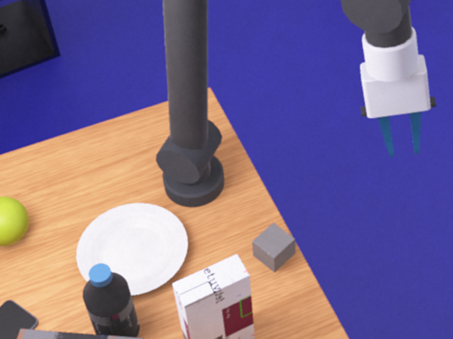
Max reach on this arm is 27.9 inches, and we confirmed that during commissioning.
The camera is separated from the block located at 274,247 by 53.2 inches.
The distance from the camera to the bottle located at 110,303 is 46.9 inches.
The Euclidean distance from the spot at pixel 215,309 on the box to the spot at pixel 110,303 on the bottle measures 5.8 inches.
